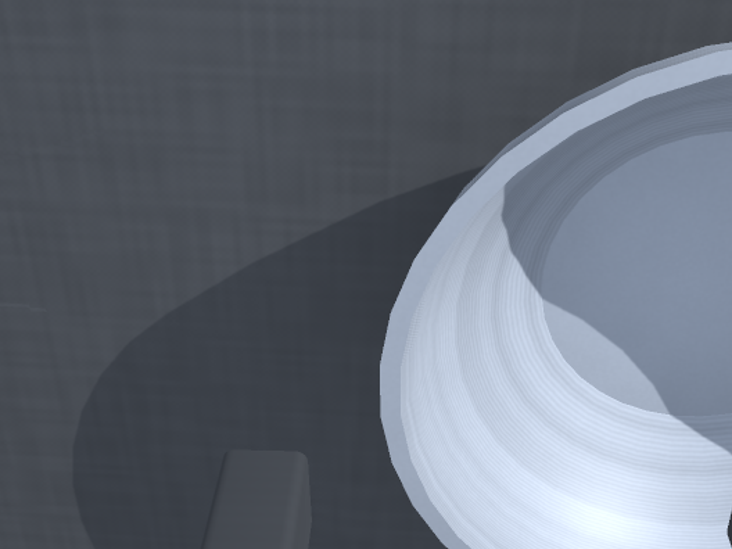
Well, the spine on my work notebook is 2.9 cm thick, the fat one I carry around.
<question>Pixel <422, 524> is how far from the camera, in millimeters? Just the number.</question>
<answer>211</answer>
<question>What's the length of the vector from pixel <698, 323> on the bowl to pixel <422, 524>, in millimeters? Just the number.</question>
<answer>73</answer>
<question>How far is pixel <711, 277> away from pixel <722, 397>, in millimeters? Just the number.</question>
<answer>26</answer>
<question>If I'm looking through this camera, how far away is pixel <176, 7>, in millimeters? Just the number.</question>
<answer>155</answer>
